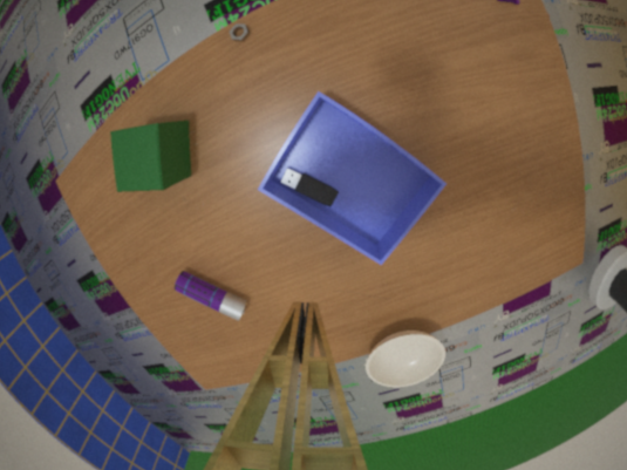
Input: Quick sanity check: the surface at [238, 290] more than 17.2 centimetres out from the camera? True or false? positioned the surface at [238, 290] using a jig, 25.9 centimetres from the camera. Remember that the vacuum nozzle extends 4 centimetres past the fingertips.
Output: true
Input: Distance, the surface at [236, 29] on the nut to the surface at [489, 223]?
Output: roughly 26 centimetres
